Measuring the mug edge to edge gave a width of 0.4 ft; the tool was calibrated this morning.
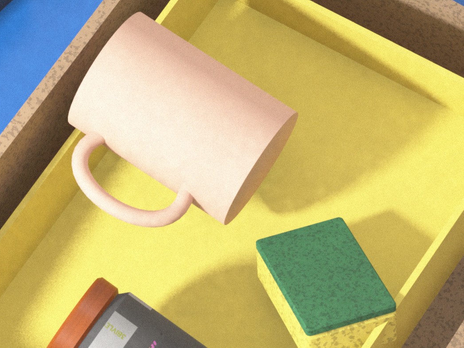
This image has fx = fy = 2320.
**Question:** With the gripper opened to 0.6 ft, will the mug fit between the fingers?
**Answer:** Yep.

